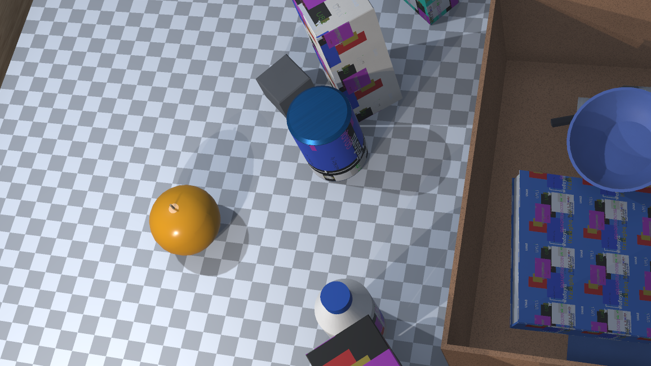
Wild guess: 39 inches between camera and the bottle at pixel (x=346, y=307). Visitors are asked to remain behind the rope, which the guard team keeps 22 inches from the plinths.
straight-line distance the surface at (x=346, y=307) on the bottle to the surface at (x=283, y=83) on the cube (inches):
13
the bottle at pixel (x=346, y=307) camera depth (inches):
38
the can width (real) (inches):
3
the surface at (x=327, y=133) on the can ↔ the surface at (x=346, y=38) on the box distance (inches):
4
